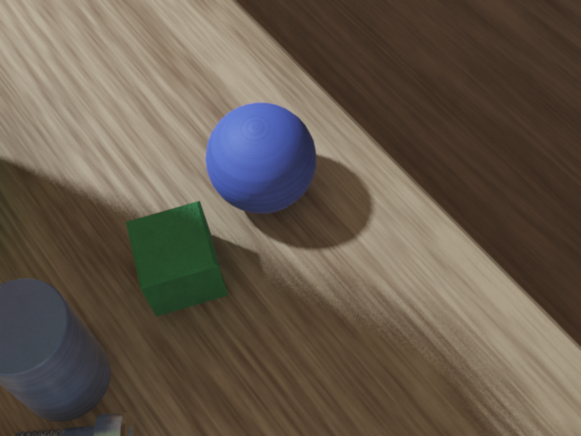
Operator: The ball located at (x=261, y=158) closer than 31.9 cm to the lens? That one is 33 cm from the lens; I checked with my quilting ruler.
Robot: nope
